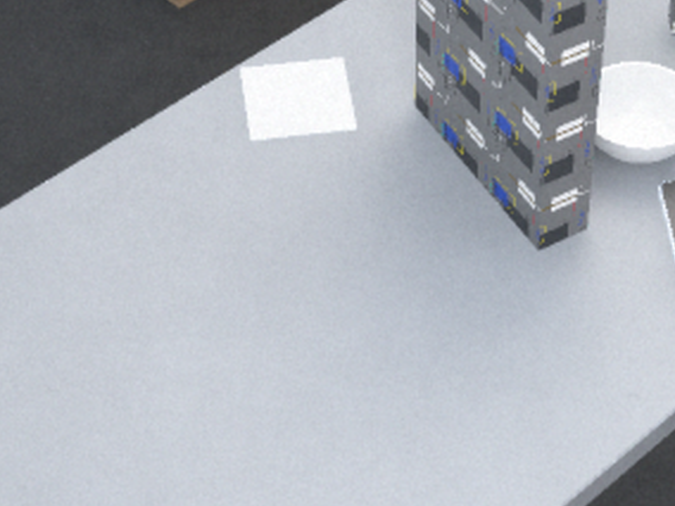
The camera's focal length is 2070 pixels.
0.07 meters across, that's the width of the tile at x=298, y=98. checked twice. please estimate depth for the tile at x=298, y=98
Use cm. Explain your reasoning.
Physical size = 7.0 cm, as given
Endpoints: (246, 105), (348, 93)
Apparent size = √((348 - 246)² + (105 - 93)²) = 103 px
Depth = focal length × physical size / apparent size = 2070 × 7.0 / 103 = 140.7 cm
